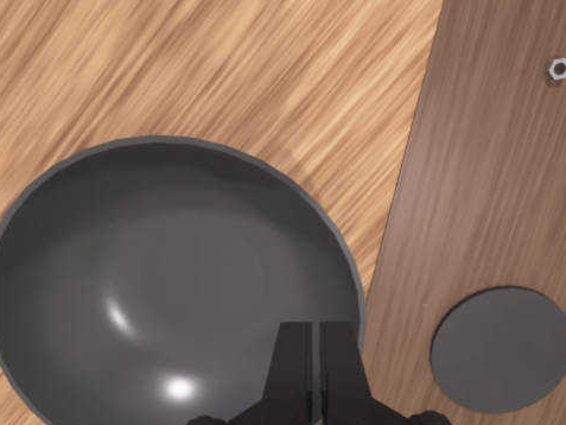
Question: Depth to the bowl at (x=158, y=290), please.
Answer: 10.5 in.

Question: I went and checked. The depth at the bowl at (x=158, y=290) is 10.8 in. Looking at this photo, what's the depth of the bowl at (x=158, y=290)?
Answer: 10.8 in.

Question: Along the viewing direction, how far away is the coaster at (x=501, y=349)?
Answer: 10.6 in.

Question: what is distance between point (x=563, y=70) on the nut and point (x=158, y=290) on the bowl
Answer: 10 in.

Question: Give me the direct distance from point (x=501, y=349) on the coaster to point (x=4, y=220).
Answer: 10.9 in.

